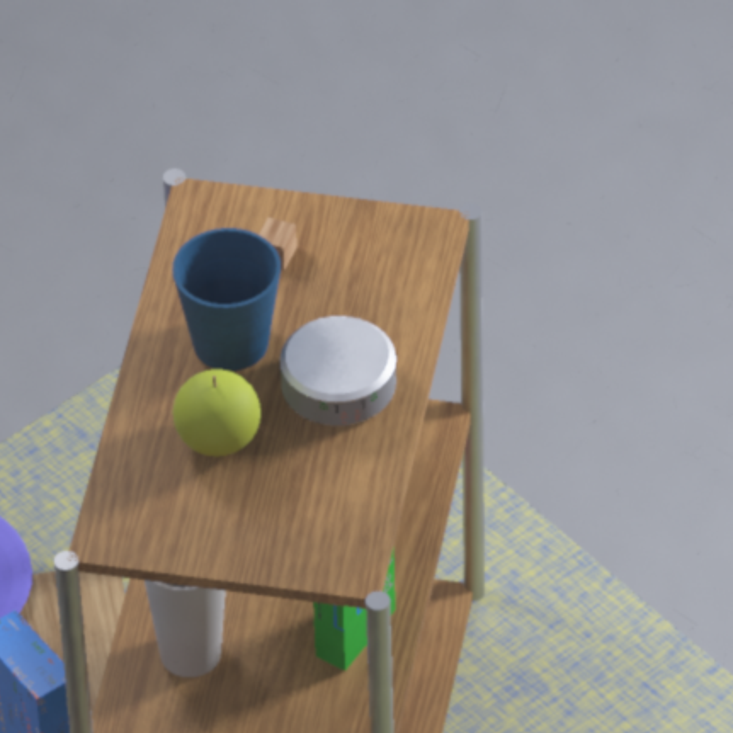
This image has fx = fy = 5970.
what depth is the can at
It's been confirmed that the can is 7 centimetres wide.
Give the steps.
Physical size = 7.0 cm (your figure)
Edge pixels: (281, 371), (395, 371)
Size in pixels = 395 − 281 = 114 px
Distance = focal length × physical size / size in pixels = 5970 × 7.0 / 114 = 366.6 cm
